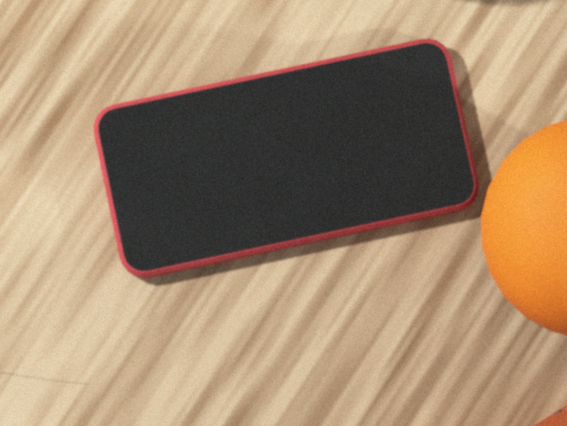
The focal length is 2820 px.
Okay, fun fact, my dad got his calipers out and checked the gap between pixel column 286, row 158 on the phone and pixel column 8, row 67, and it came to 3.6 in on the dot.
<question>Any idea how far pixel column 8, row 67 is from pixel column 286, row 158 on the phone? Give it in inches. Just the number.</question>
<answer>3.6</answer>
